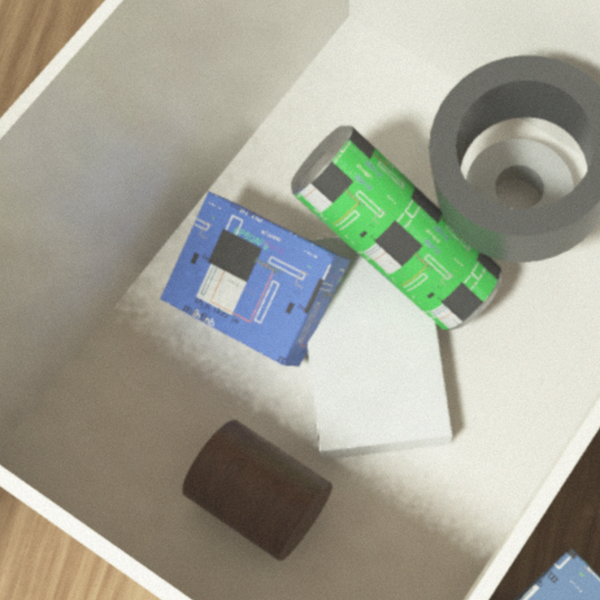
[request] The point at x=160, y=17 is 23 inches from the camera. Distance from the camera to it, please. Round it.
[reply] 23 inches
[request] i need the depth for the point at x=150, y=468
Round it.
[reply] 27 inches
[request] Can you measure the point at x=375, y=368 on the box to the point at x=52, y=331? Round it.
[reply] 8 inches
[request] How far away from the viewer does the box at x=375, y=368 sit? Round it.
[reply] 27 inches
